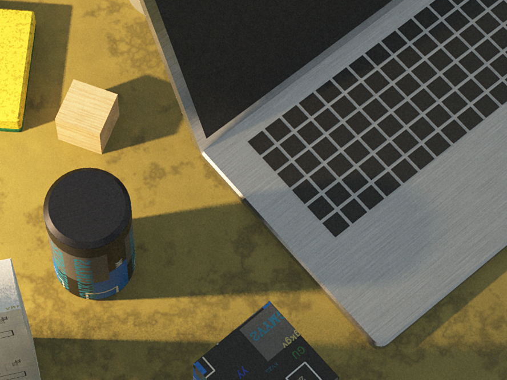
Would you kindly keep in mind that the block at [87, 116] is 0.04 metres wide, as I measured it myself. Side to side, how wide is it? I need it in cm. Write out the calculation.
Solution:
Physical size = 4.0 cm, as given
So the width is 4.0 cm.
